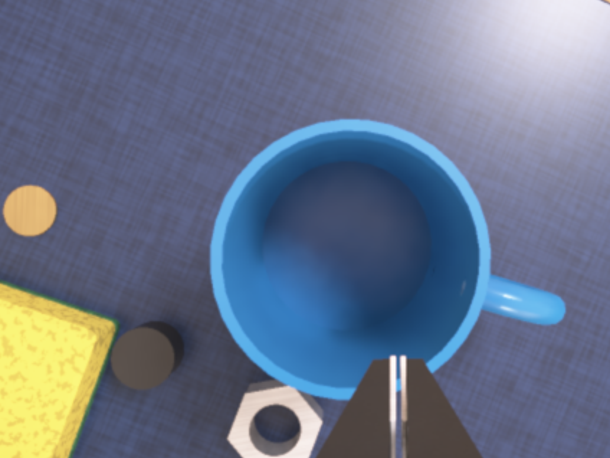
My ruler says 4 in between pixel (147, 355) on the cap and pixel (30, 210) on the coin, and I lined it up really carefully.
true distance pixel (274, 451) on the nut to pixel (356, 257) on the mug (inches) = 4
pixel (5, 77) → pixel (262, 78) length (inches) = 5
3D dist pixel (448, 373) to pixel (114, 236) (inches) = 8
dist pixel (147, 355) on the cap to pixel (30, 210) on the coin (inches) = 4
